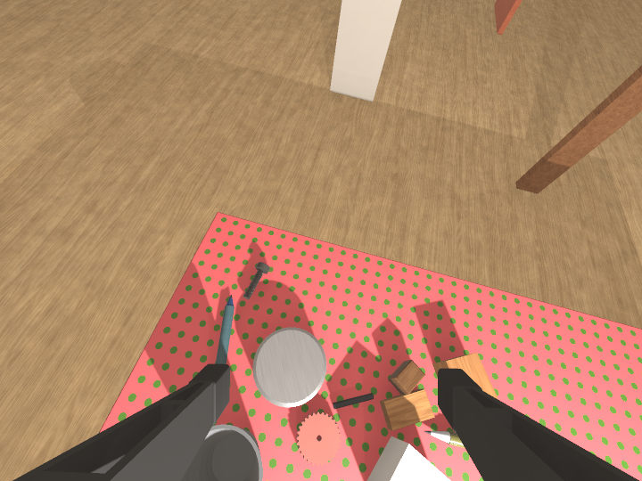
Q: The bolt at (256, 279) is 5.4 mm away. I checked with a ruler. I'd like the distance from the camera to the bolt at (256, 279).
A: That 5.4 mm doesn't fit this picture. I'd estimate 389 mm.
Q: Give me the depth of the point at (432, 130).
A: Roughly 1609 mm.
